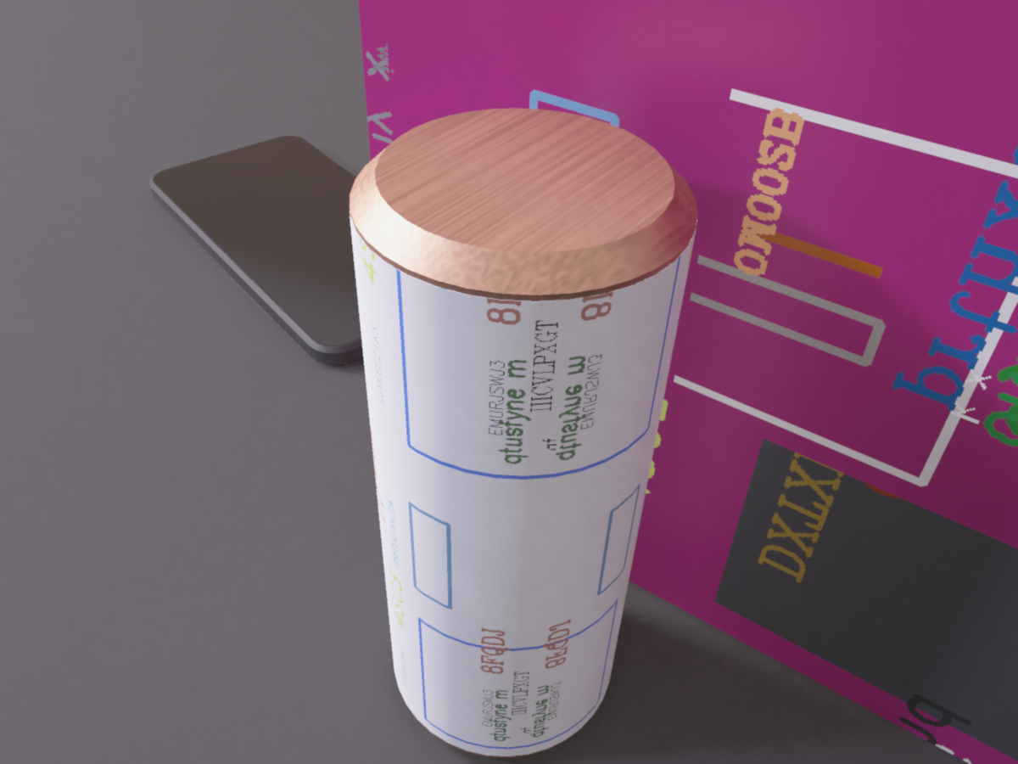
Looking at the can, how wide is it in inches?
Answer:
about 2 inches
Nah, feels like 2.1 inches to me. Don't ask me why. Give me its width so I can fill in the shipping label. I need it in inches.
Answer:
about 2 inches
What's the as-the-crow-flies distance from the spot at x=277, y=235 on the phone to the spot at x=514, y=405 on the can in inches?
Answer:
about 9.8 inches
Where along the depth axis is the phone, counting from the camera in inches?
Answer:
about 13.9 inches
